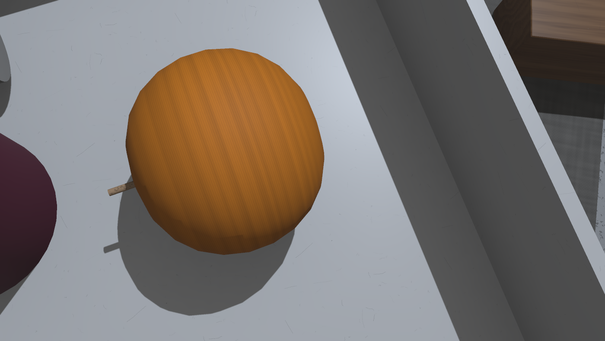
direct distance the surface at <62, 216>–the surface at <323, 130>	4.6 inches
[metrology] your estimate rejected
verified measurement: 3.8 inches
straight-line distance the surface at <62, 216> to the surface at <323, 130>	3.8 inches
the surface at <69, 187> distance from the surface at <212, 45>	2.9 inches
